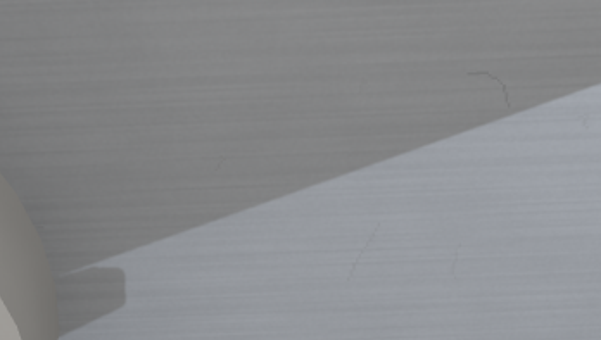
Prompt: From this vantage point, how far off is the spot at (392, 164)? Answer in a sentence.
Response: Seen from the camera, the spot at (392, 164) lies at a depth of 209 millimetres.

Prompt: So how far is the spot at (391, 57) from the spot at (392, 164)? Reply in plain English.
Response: Straight-line distance, the spot at (391, 57) to the spot at (392, 164): 20 millimetres.

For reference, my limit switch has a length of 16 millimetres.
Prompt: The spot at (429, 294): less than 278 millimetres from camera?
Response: yes

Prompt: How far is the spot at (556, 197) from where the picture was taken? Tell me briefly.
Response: The scene depth at the spot at (556, 197) is 213 millimetres.

